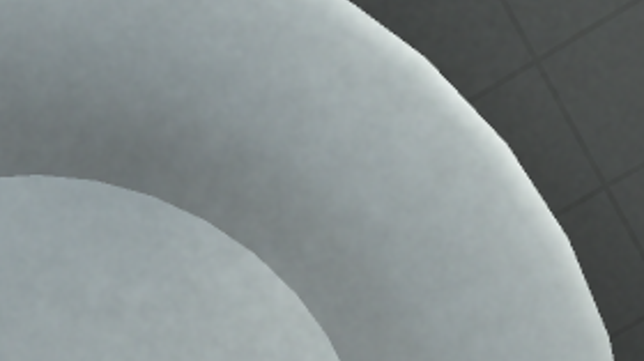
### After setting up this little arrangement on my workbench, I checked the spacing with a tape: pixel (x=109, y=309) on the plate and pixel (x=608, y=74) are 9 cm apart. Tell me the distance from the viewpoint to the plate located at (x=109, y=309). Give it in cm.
15 cm from the camera.

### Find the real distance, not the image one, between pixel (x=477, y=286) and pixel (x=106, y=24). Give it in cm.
Straight line: 6.5 cm.

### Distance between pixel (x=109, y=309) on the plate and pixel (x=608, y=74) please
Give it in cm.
Using the given value, 9 cm.

